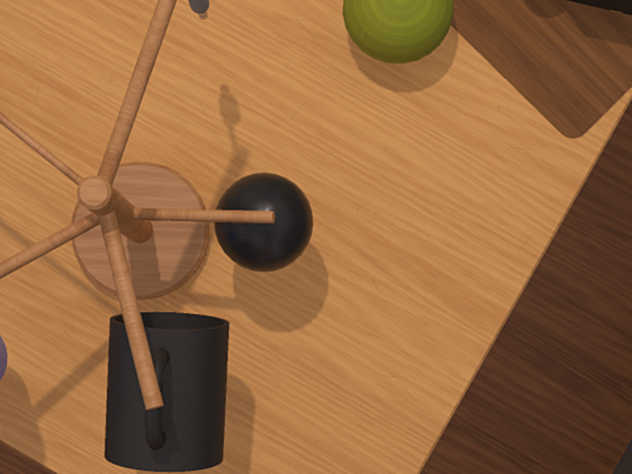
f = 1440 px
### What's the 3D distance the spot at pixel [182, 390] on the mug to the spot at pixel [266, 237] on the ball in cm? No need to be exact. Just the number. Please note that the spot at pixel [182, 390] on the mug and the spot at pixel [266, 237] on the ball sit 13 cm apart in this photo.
13

